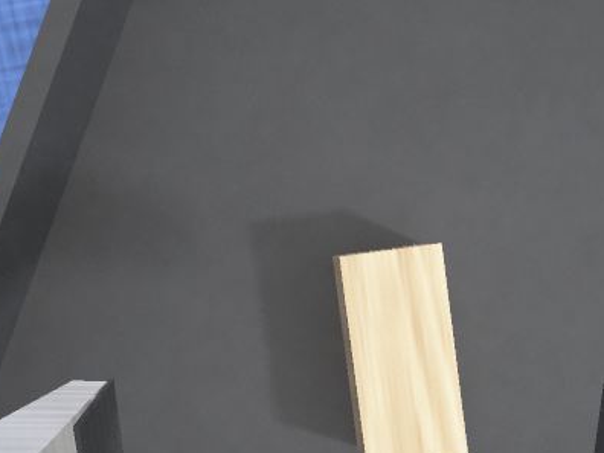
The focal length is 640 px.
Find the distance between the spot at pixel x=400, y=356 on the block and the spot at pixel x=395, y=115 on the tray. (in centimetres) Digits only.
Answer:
7.6
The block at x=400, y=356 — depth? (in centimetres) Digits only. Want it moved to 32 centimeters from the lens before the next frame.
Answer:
17.5
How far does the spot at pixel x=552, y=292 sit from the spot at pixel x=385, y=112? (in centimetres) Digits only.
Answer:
7.9
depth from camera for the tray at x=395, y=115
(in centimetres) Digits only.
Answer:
20.2
